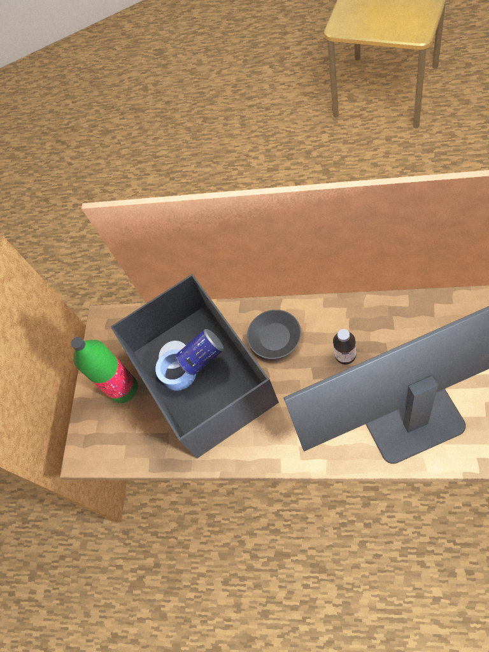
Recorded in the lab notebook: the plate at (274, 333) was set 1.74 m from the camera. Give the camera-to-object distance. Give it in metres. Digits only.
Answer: 1.74
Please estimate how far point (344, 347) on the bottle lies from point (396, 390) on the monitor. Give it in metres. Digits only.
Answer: 0.28
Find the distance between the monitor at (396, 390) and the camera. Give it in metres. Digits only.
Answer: 1.32
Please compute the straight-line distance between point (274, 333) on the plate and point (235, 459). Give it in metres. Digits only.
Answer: 0.36
